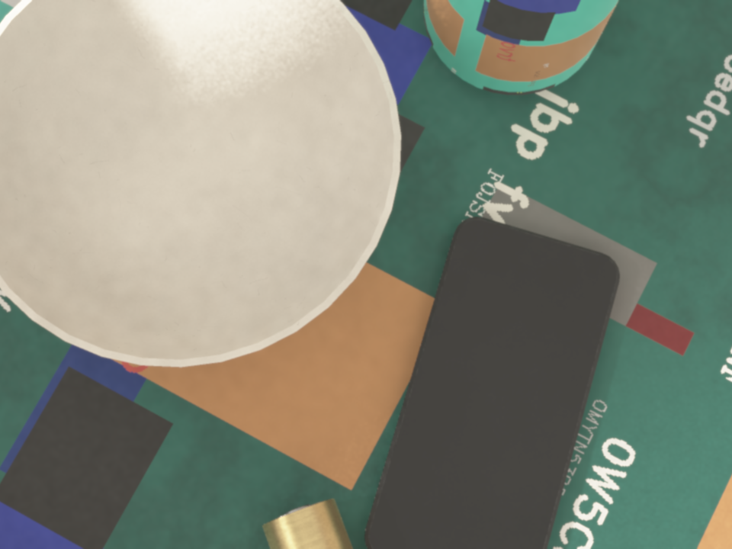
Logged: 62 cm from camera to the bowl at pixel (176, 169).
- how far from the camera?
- Depth: 62 cm.
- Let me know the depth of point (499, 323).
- 60.5 cm.
